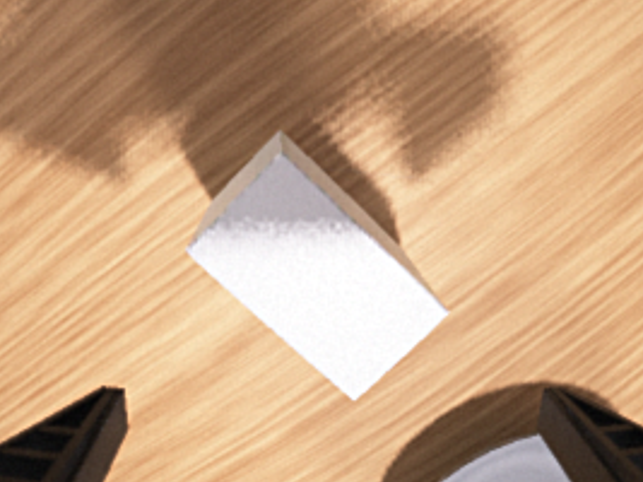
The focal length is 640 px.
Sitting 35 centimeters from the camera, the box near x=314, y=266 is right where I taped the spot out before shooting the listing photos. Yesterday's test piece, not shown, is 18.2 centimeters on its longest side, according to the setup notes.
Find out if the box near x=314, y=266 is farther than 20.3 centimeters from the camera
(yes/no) Yes.
